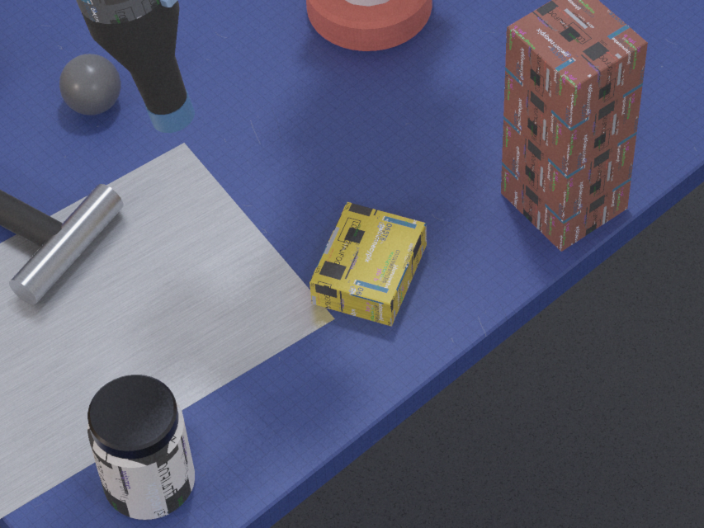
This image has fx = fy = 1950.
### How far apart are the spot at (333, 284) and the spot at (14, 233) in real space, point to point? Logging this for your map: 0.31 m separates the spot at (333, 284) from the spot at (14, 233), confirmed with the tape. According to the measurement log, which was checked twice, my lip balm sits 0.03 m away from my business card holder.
0.31 m

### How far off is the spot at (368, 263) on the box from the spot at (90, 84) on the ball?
0.33 m

